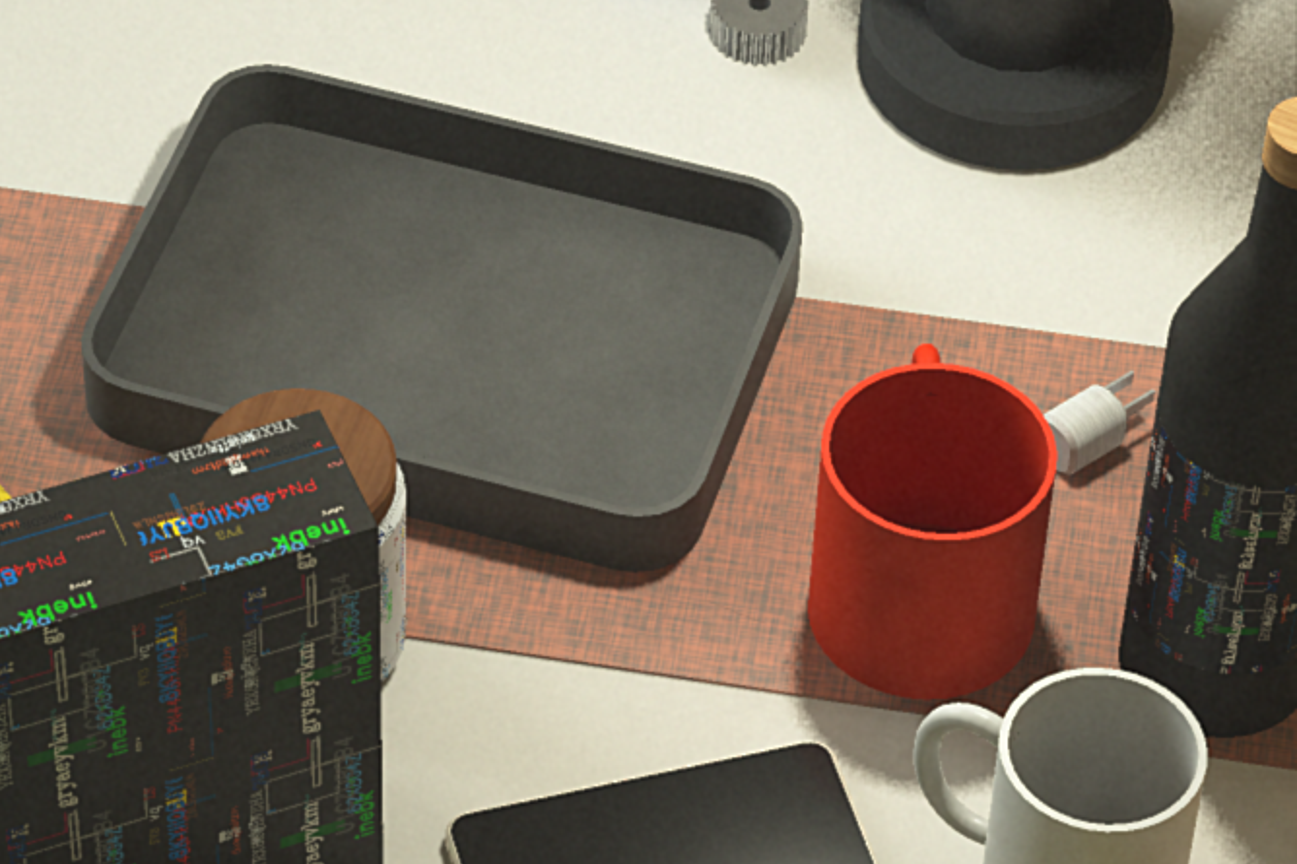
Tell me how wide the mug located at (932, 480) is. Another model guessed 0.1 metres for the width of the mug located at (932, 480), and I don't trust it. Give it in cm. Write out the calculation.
Distance from the camera ~ 200.2 cm
Endpoints: (815, 512), (1047, 532)
Span in pixels = sqrt((1047 - 815)**2 + (532 - 512)**2) = 233 px
Focal length ~ 5200 px
Physical span = distance from the camera * span in pixels / focal length = 200.2 * 233 / 5200 = 9.0 cm
